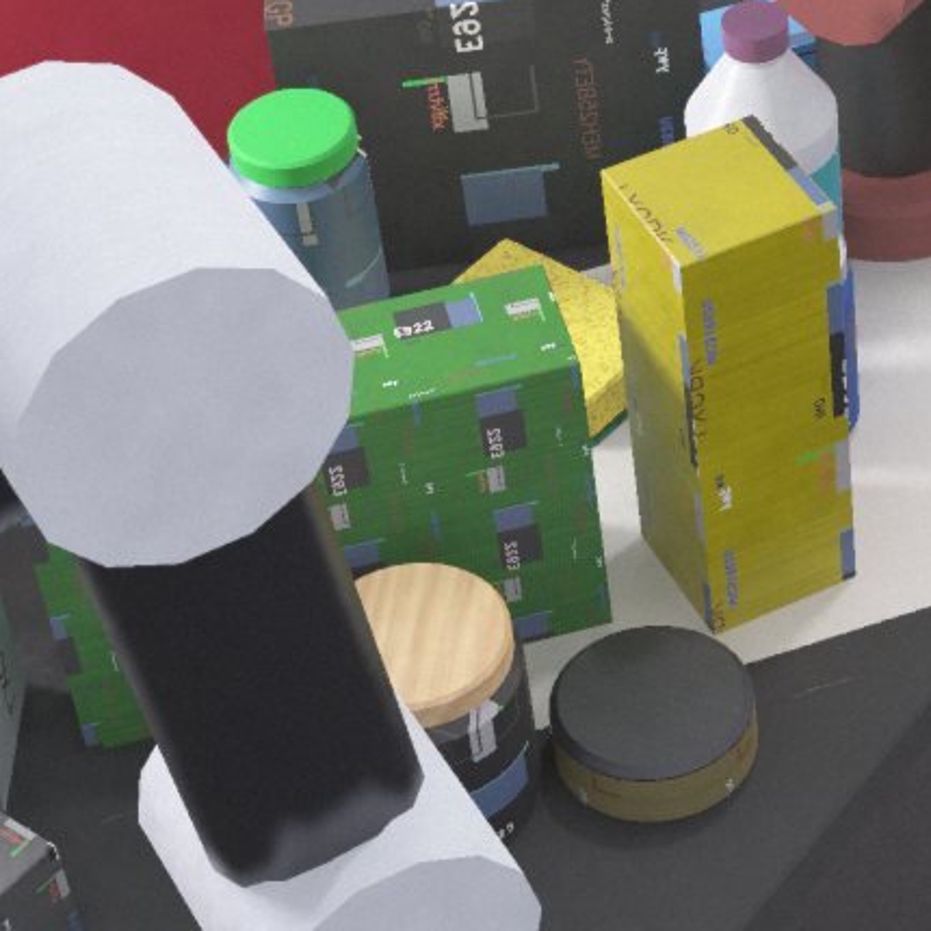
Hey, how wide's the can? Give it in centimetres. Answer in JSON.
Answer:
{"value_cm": 8}
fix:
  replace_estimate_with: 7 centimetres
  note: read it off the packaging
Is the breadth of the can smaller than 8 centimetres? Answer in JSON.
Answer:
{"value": true}
